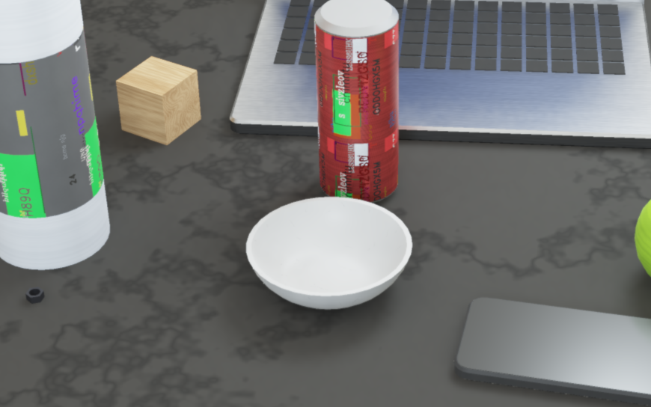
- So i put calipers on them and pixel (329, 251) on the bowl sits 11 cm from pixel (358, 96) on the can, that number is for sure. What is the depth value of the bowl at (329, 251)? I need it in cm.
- 104.1 cm
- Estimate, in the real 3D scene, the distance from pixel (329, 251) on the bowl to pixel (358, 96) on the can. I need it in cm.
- 11 cm
